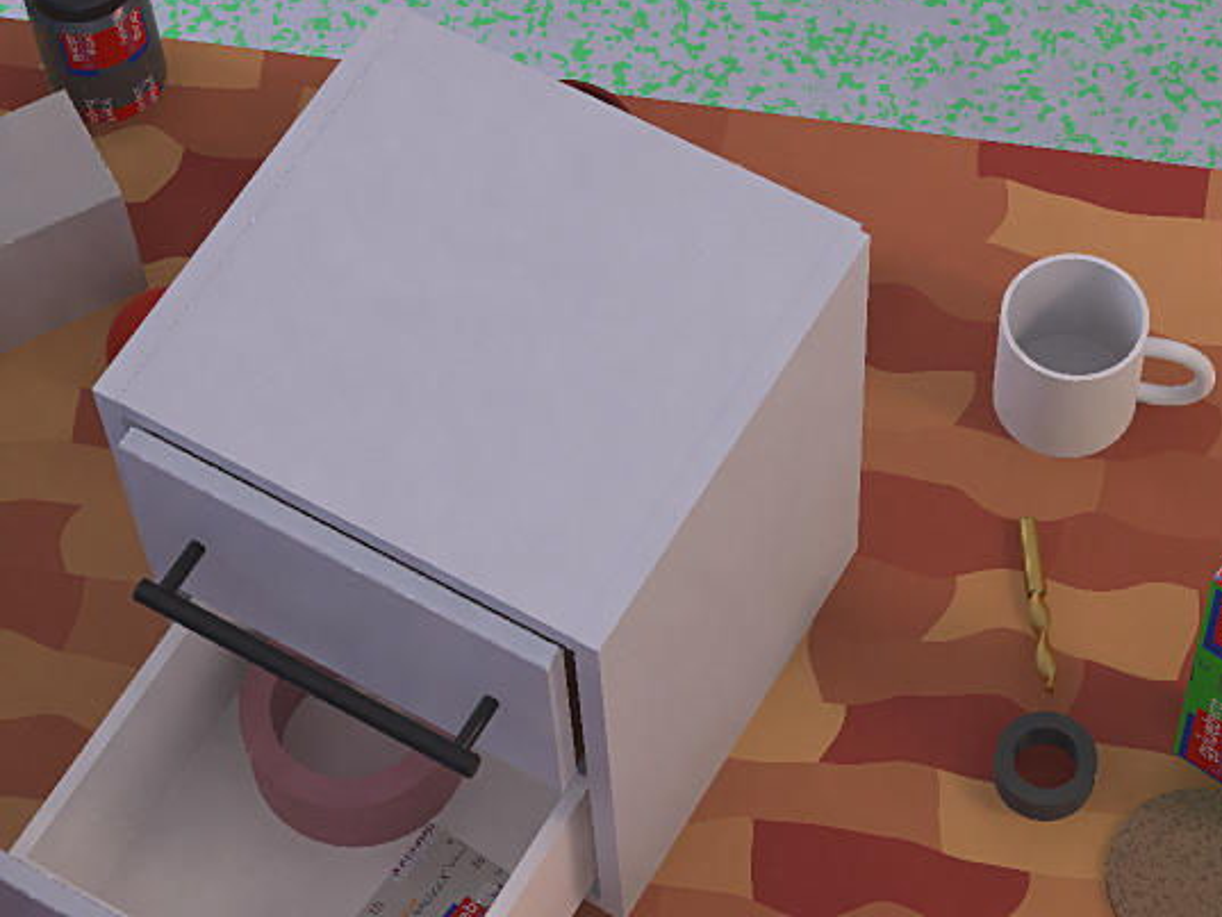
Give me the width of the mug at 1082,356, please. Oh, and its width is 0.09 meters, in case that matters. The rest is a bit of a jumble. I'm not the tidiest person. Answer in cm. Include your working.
Physical size ≈ 9.0 cm (as stated)
Answer: 9.0 cm
